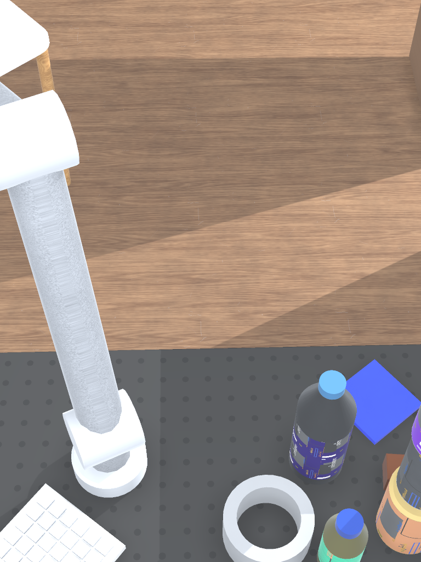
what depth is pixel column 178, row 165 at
Close to 240.2 centimeters.

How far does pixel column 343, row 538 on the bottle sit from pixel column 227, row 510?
approx 14.8 centimeters

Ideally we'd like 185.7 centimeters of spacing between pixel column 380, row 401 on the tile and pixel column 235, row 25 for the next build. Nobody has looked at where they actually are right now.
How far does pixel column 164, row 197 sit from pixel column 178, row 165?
Straight line: 11.3 centimeters.

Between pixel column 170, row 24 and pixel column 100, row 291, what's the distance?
They're about 96.1 centimeters apart.

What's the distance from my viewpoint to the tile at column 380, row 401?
Roughly 123.6 centimeters.

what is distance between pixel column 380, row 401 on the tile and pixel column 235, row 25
It's about 174.7 centimeters.

